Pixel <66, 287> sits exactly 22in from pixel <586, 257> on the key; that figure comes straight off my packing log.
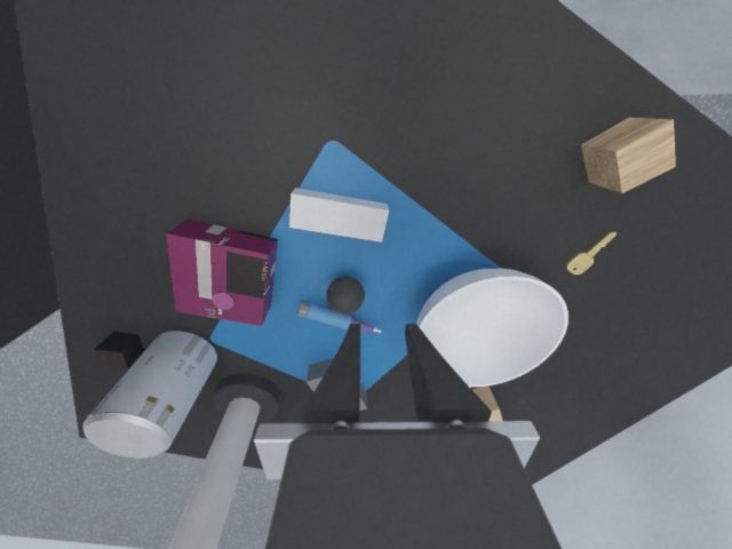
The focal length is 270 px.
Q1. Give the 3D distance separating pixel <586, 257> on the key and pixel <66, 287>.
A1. 22in

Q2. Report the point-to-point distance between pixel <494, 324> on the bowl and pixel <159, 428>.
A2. 14.4in

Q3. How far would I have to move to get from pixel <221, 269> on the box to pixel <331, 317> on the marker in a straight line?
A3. 4.8in

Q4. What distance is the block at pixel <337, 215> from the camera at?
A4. 9.6in

